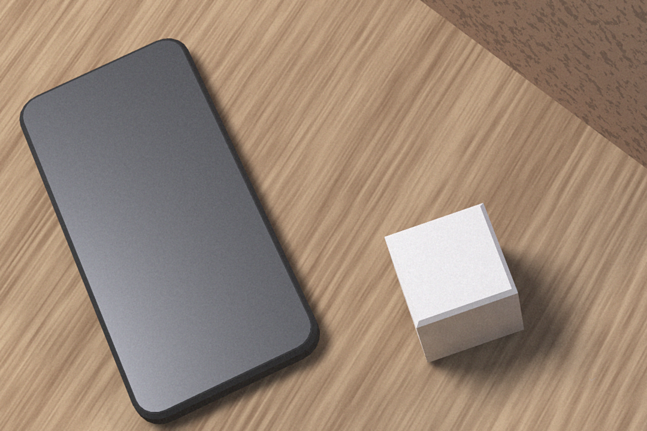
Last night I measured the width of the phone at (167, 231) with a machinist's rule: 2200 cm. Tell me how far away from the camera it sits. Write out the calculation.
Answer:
2200 cm can't be right, so I'll go by the picture.
Actual size ≈ 6.8 cm
Edges: (79, 270), (253, 188)
Size in the image = √((253 − 79)² + (270 − 188)²) = 192 px
Focal length ≈ 1660 px
Distance = focal length × actual size ÷ size in the image = 1660 × 6.8 ÷ 192 = 58.8 cm
